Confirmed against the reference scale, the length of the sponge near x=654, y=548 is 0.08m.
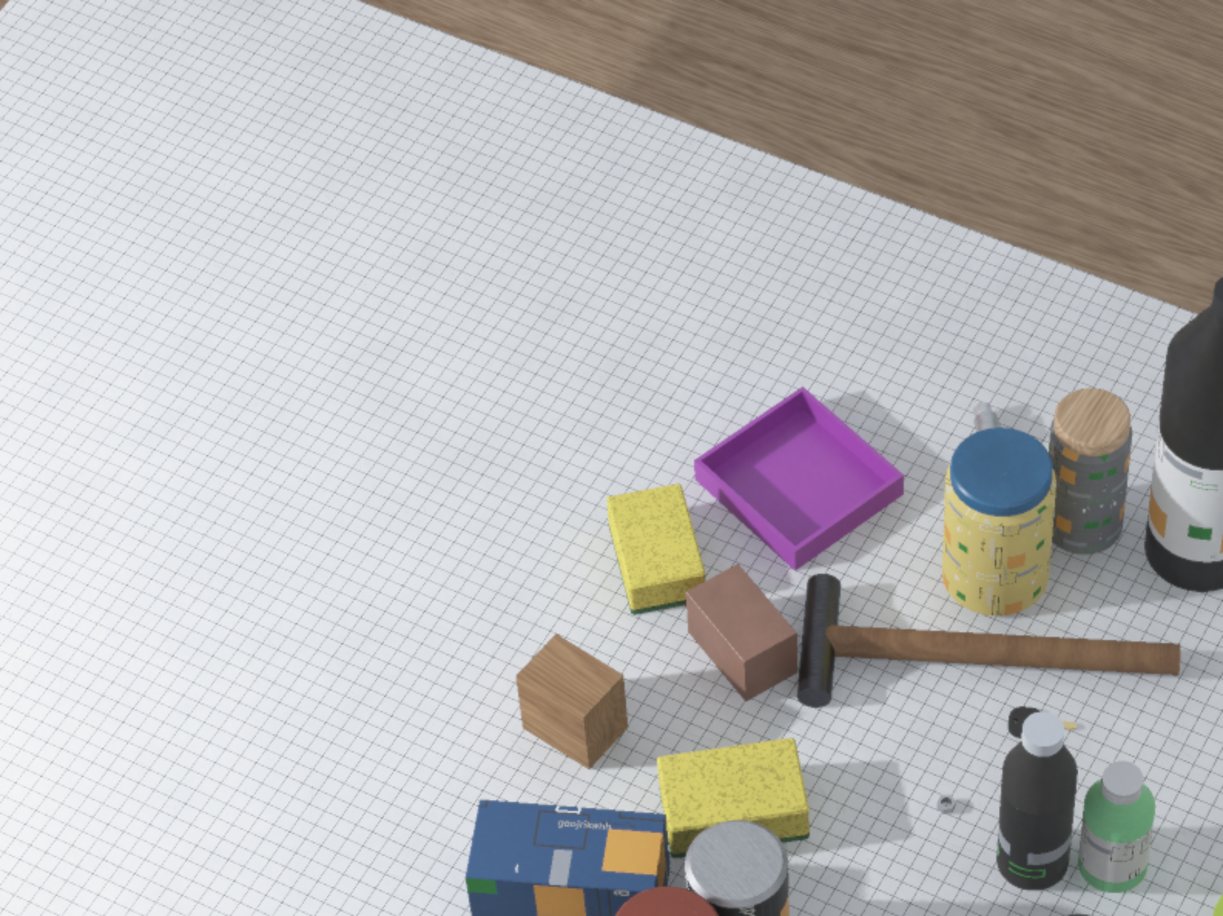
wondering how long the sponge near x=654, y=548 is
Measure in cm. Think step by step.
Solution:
Real span = 8.0 cm, as given
No estimate is needed, so the answer is 8.0 cm.
